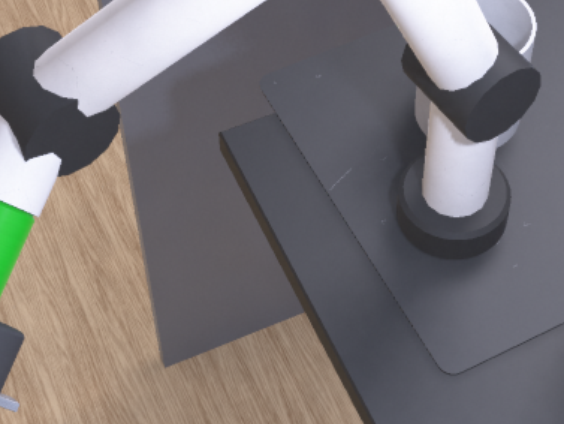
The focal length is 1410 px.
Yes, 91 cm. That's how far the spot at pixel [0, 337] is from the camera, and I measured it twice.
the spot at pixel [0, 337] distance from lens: 91 cm
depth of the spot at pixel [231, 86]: 169 cm
